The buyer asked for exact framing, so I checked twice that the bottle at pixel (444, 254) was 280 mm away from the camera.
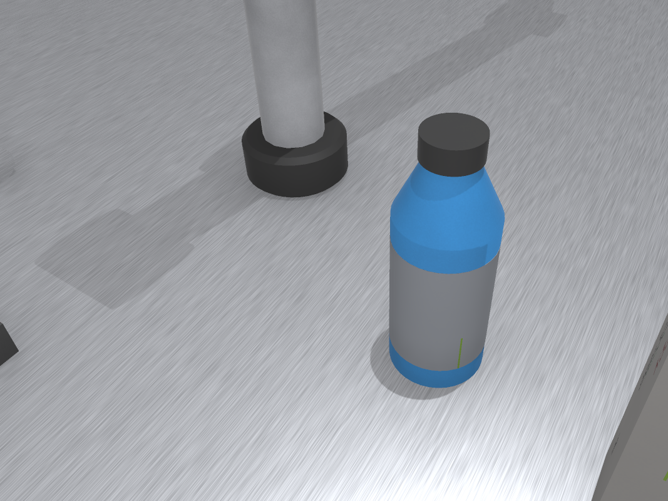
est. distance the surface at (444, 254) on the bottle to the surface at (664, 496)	123 mm
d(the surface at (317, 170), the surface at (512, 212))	142 mm
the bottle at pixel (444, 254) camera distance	280 mm
